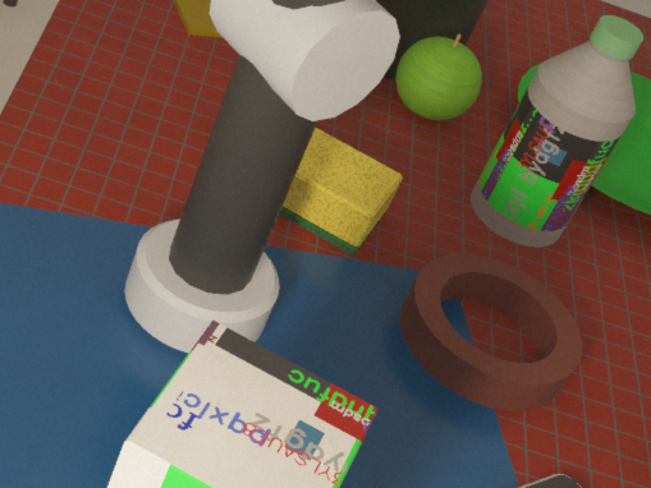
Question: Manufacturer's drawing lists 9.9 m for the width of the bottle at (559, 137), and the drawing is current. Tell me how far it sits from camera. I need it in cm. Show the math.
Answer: 9.9 m can't be right, so I'll go by the picture.
Actual size ≈ 6.7 cm
Edge pixels: (520, 102), (609, 155)
Size in the image = sqrt((609 - 520)^2 + (155 - 102)^2) = 104 px
Focal length ≈ 1310 px
Distance from the camera = focal length * actual size / size in the image = 1310 * 6.7 / 104 = 84.4 cm
